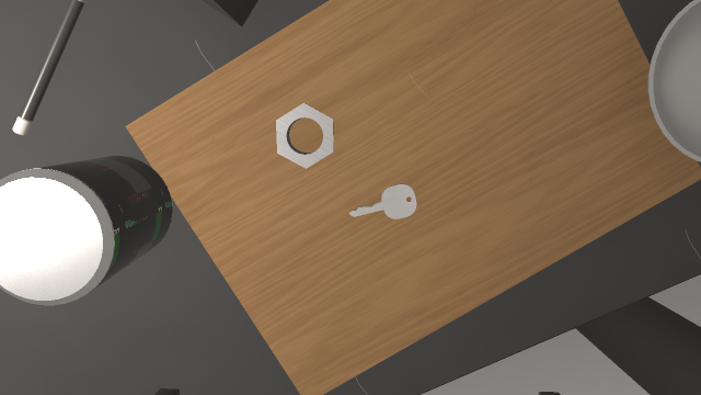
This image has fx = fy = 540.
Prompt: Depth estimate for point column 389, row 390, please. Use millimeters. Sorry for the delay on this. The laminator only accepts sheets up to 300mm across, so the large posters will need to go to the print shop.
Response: 418mm

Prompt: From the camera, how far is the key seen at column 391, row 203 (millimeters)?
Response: 391mm

